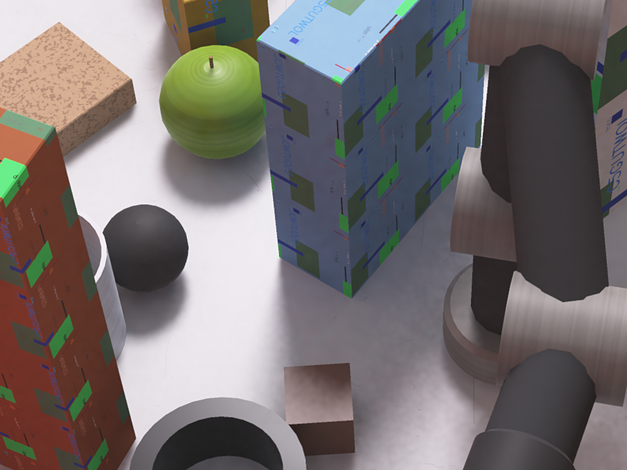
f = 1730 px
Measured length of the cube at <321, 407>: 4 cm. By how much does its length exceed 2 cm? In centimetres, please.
2 cm.
